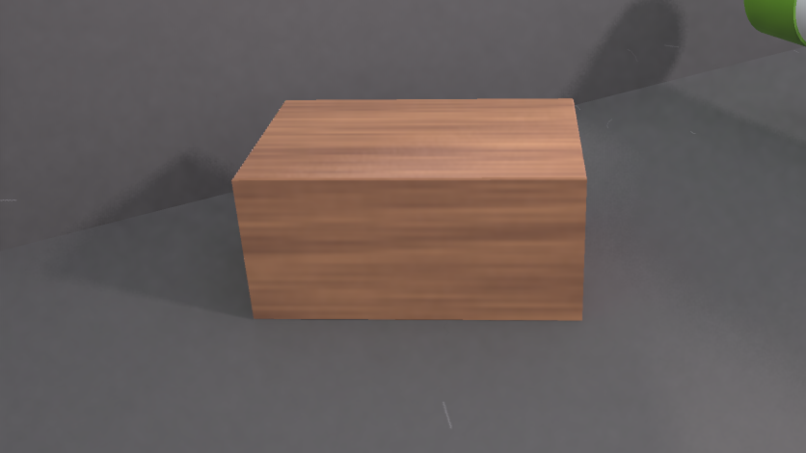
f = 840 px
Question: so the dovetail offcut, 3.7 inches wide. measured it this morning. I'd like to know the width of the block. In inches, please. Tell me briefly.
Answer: Maybe 2.4 inches.

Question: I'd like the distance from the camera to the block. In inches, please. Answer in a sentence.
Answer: I'd estimate 5.8 inches.

